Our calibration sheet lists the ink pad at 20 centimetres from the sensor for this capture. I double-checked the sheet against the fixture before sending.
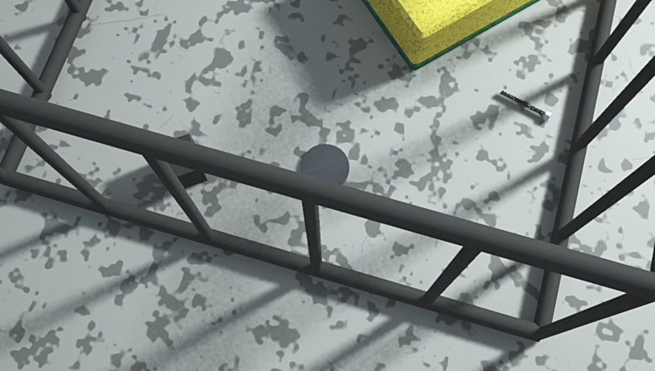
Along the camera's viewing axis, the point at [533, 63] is 36.8 centimetres out.
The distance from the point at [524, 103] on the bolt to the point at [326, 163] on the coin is 10.3 centimetres.
